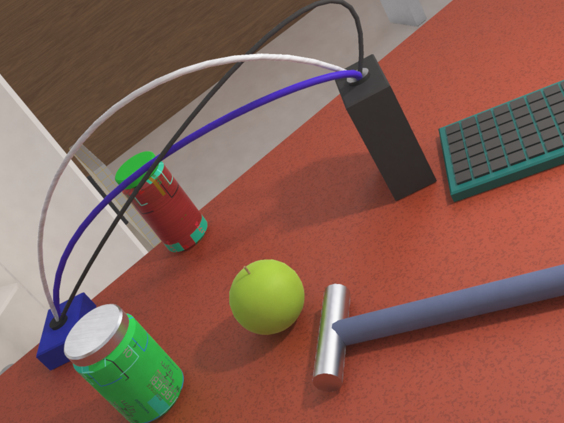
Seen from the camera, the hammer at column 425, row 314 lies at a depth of 64.4 cm.
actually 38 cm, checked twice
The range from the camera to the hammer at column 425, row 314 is 38 cm.
